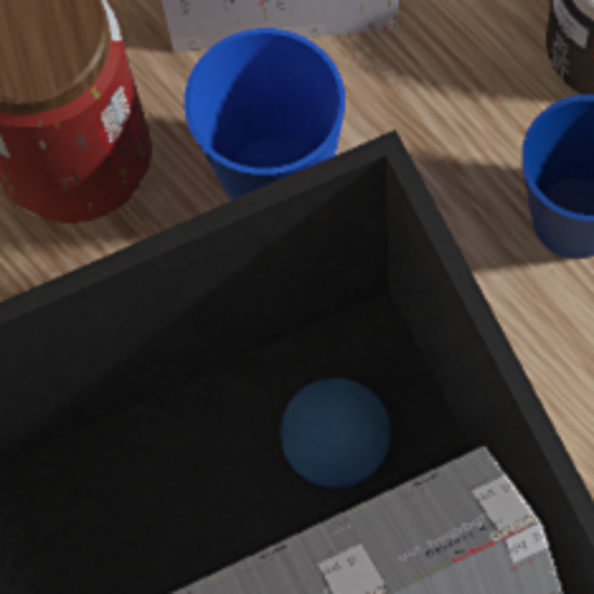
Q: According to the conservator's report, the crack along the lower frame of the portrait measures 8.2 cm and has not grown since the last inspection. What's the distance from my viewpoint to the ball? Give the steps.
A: Physical size ≈ 5.4 cm
Edges: (283, 432), (389, 432)
Apparent size = 389 - 283 = 106 px
Focal length ≈ 1810 px
Distance = focal length * physical size / apparent size = 1810 * 5.4 / 106 = 92.2 cm
